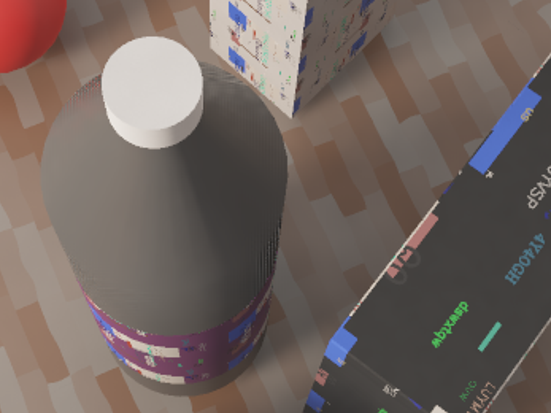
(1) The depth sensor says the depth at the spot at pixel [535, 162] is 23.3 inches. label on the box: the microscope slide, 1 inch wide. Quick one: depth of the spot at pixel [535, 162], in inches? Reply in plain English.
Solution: No need to estimate: it's 23.3 inches.
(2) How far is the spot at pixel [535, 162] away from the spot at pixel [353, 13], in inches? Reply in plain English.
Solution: It comes to 10 inches.
